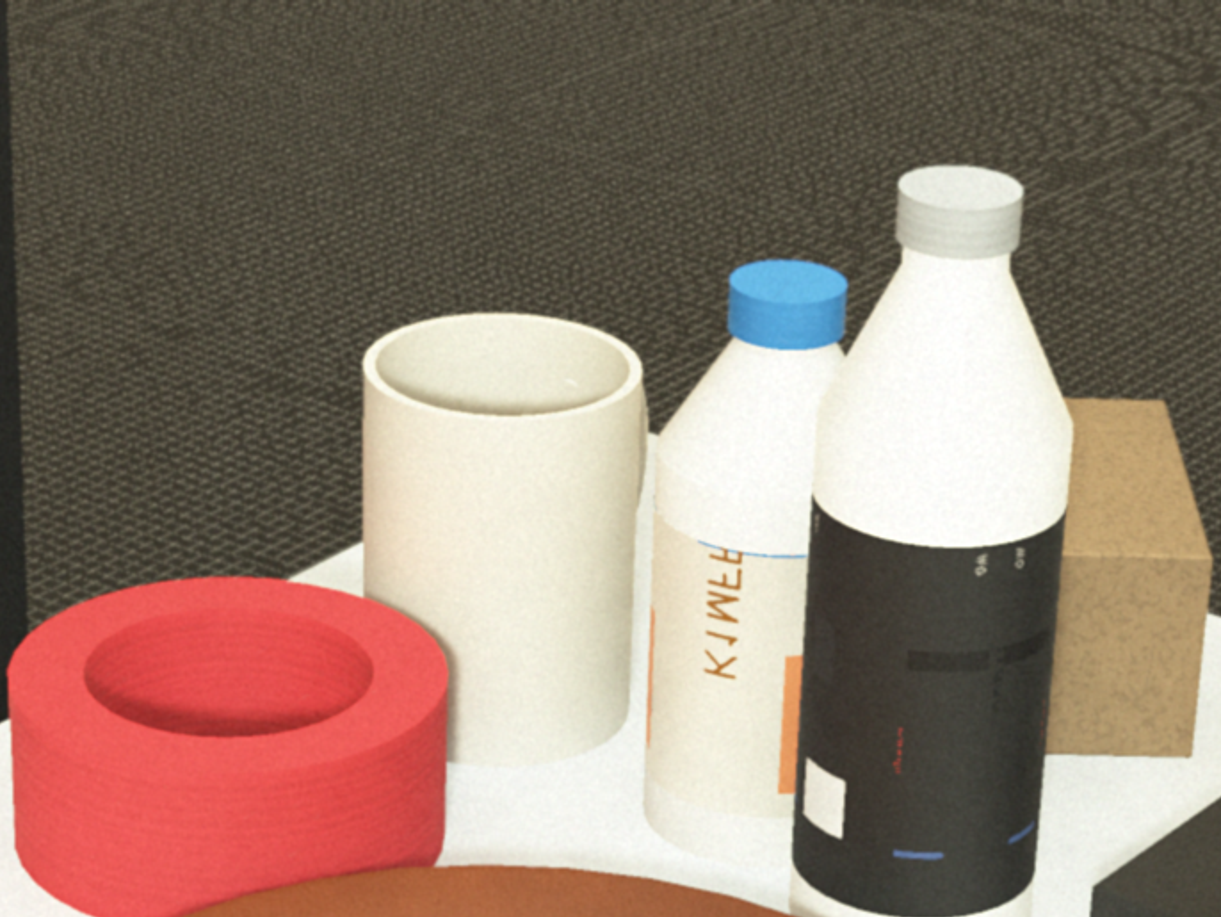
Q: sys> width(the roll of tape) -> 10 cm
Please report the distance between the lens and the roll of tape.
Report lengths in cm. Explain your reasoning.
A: True size ≈ 10.0 cm (your figure)
Edge pixels: (11, 761), (445, 745)
Size in pixels = sqrt((445 - 11)^2 + (761 - 745)^2) = 434 px
Focal length ≈ 4320 px
Distance from the camera = focal length * true size / size in pixels = 4320 * 10.0 / 434 = 99.5 cm
